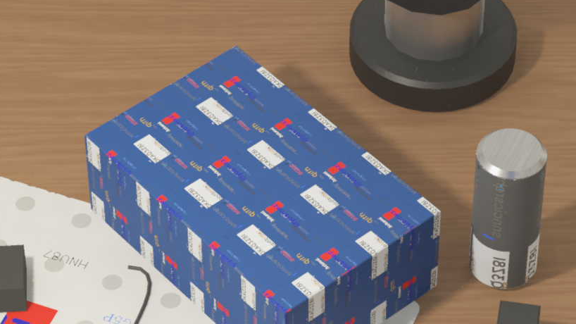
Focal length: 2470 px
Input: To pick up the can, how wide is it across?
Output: Probably around 5 cm.
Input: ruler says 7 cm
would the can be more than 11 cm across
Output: no
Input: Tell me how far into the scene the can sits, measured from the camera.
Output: 248 cm.
